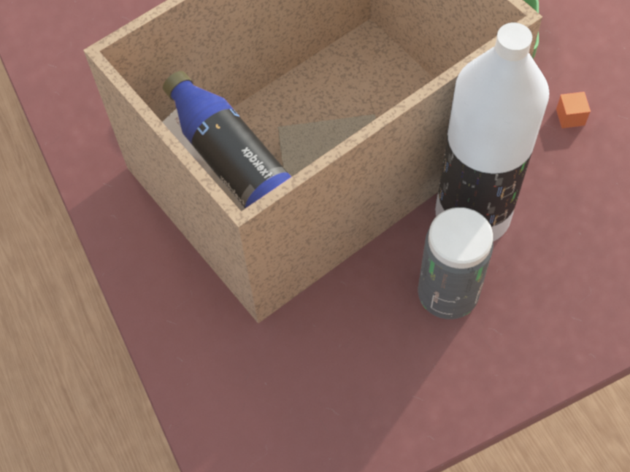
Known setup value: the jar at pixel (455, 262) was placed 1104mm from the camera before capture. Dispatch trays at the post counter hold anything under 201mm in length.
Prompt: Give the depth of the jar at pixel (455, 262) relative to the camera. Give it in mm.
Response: 1104mm

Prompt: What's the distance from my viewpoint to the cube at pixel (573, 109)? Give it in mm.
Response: around 1350mm

